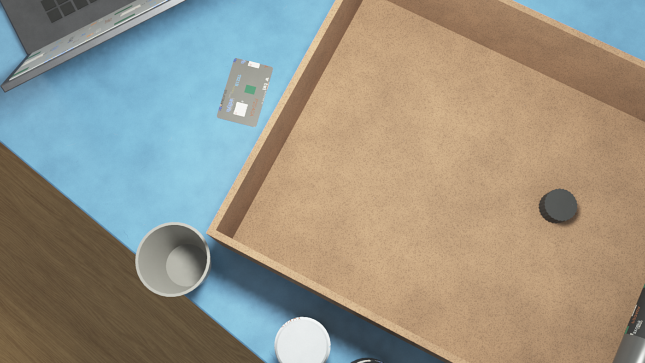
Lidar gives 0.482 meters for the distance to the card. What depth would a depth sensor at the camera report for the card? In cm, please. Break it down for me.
Distance from the camera ≈ 48.2 cm (your figure)
There's nothing to calculate: the depth is 48.2 cm.
